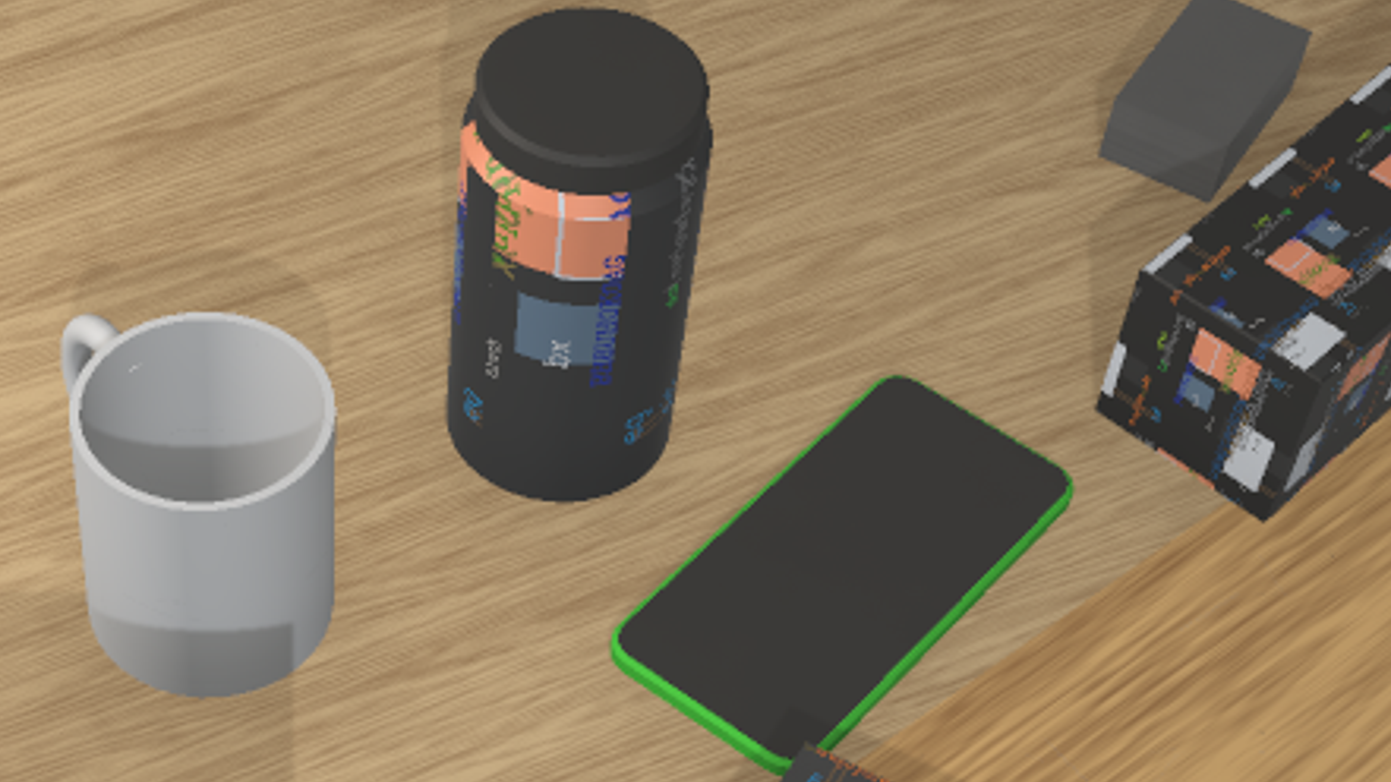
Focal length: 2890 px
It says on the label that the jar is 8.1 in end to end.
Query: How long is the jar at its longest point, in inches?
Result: 8.1
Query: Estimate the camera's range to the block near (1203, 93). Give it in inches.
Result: 52
